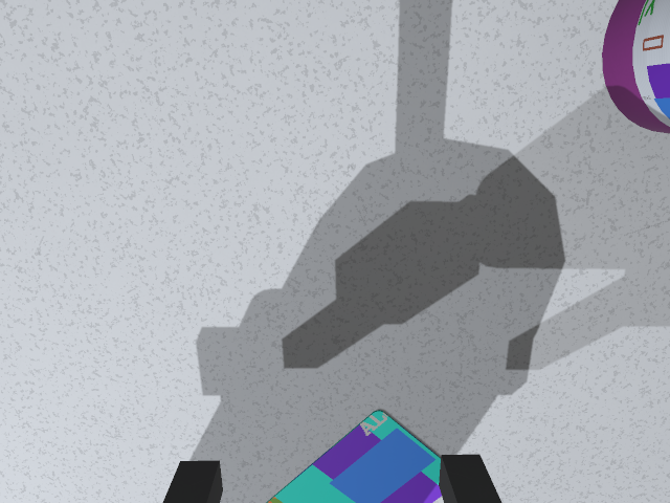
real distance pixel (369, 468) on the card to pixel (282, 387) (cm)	5.5
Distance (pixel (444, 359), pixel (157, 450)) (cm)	12.8
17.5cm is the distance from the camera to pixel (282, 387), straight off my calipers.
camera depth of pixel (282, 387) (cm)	17.5
